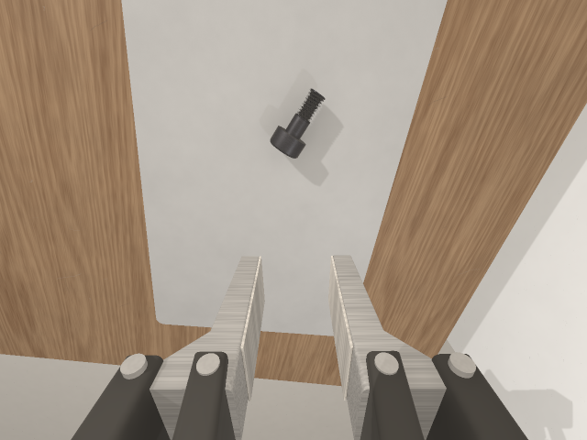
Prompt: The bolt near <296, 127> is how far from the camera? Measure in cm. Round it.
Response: 29

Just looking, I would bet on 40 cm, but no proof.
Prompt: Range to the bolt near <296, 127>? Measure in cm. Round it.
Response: 29

